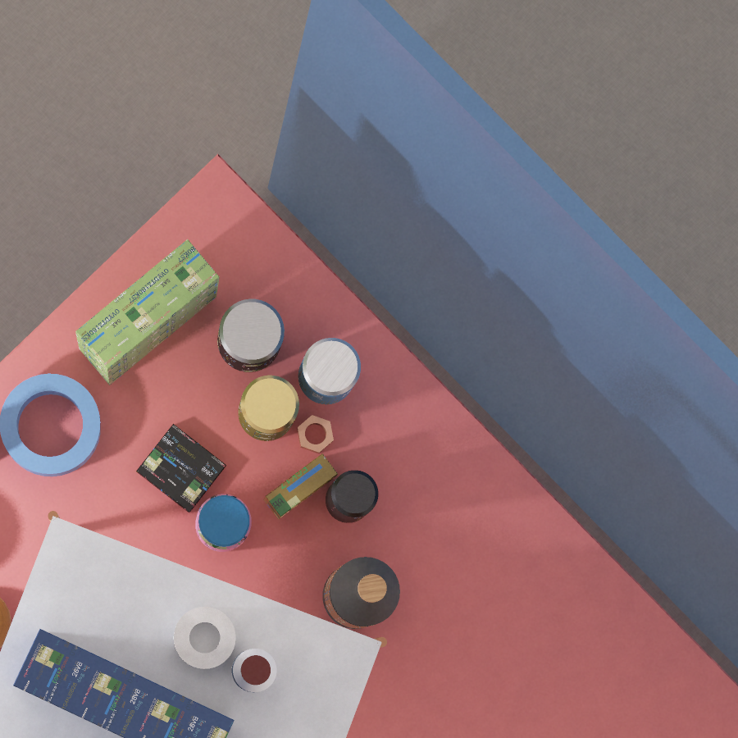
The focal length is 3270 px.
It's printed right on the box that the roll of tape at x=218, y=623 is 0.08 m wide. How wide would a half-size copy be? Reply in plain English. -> That would be 0.04 m.
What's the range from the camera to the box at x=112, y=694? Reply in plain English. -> In camera coordinates, the box at x=112, y=694 has a depth of 4.08 m.
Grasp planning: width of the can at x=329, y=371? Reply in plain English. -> For the can at x=329, y=371, the width is 0.08 m.
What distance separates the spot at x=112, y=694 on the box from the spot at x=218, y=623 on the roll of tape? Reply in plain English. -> The distance from the spot at x=112, y=694 on the box to the spot at x=218, y=623 on the roll of tape is 0.23 m.
